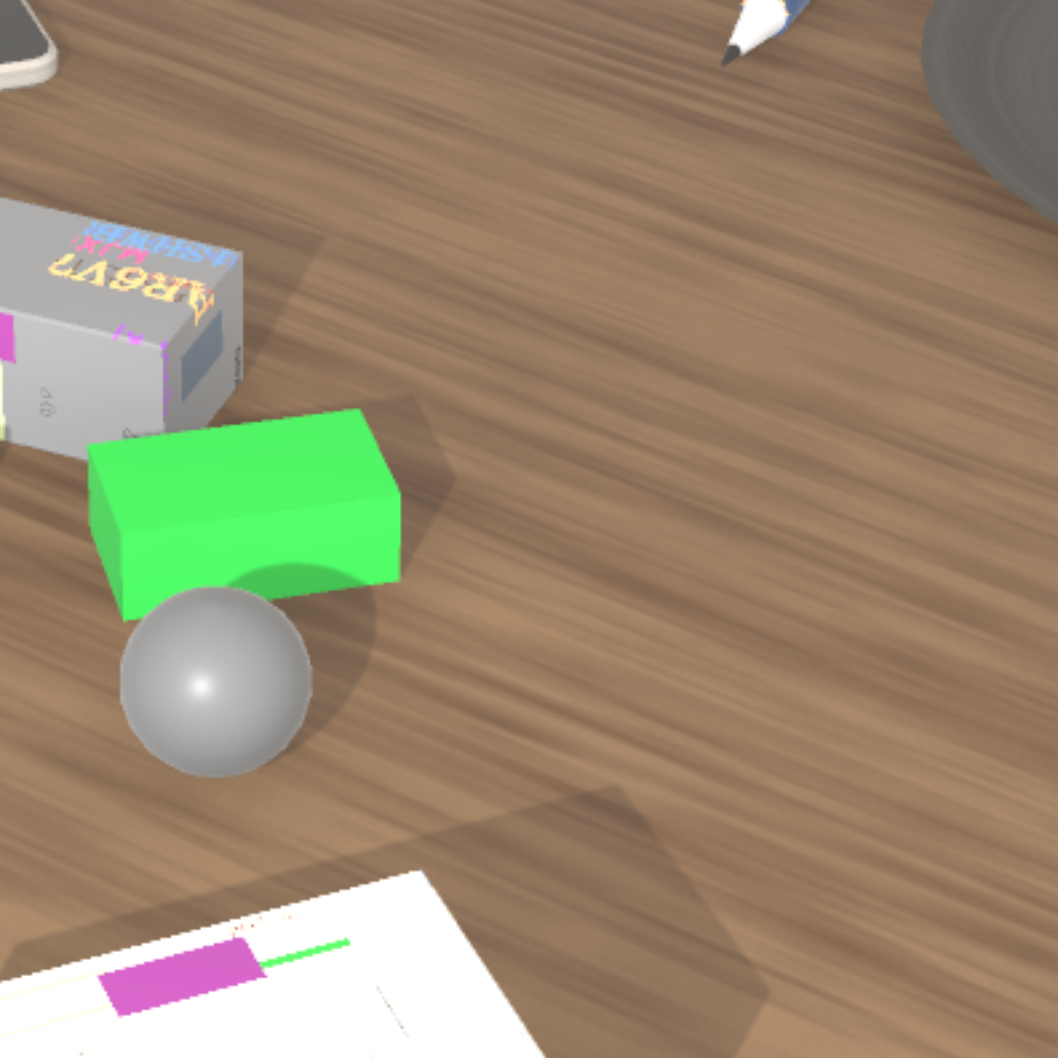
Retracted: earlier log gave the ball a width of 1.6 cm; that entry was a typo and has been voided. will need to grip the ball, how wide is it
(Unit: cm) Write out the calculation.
Depth ≈ 74.5 cm
Endpoints: (121, 681), (311, 681)
Apparent span = 311 − 121 = 190 px
Focal length ≈ 3630 px
Real span = depth × apparent span / focal length = 74.5 × 190 / 3630 = 3.9 cm
